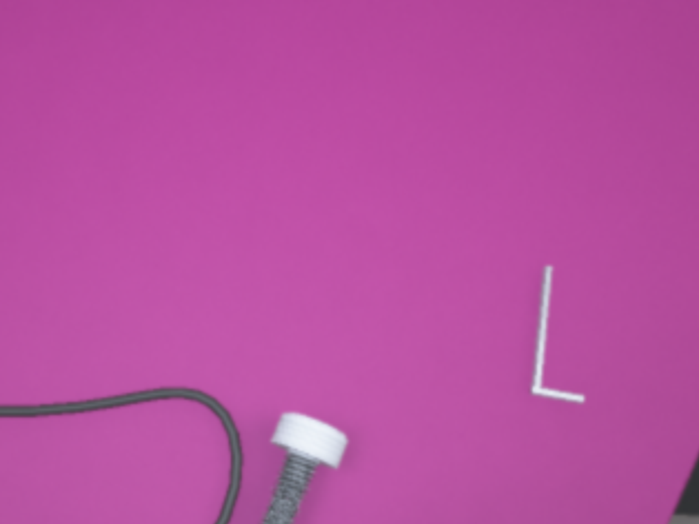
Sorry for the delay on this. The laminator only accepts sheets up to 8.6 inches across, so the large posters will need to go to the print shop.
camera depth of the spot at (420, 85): 14.5 inches.
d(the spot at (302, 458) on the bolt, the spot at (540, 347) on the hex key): 4.9 inches.
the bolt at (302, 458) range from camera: 10.9 inches.
